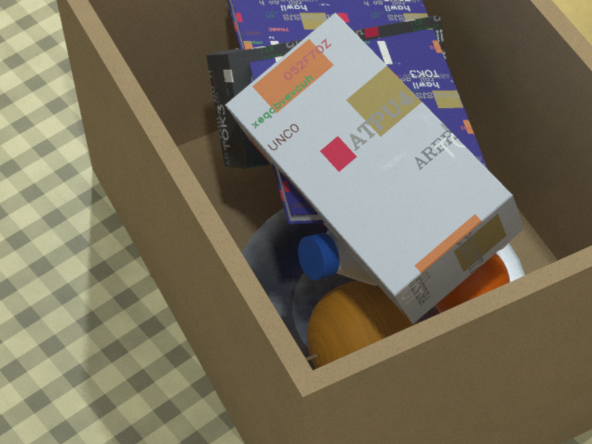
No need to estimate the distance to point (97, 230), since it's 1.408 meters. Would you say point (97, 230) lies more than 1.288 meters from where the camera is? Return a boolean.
true
